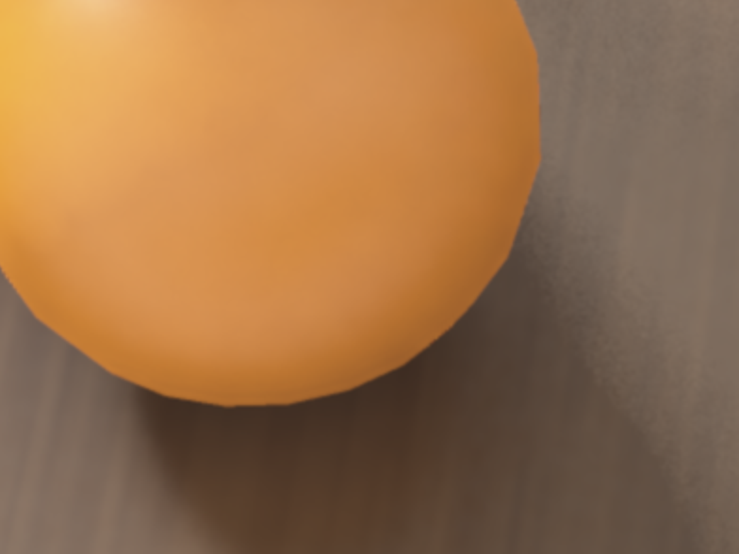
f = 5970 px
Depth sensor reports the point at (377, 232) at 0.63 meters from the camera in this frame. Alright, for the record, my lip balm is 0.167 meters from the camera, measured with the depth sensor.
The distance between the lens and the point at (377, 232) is 0.63 meters.
